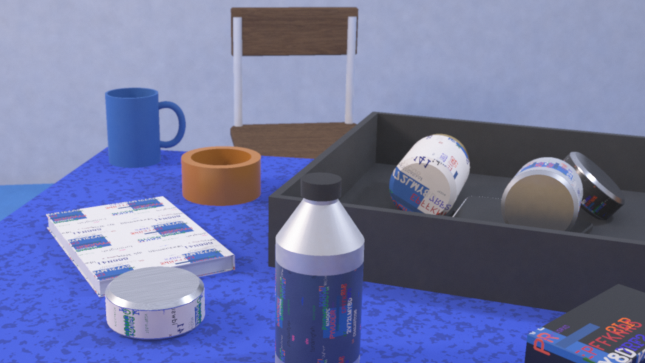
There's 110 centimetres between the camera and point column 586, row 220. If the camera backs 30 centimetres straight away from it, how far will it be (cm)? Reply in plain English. Going by the figure you gave, it's 140 centimetres.
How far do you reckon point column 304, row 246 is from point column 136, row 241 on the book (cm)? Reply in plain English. The Euclidean distance from point column 136, row 241 on the book to point column 304, row 246 measures 34.4 centimetres.
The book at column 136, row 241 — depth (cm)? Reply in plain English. The depth of the book at column 136, row 241 is 96.1 centimetres.
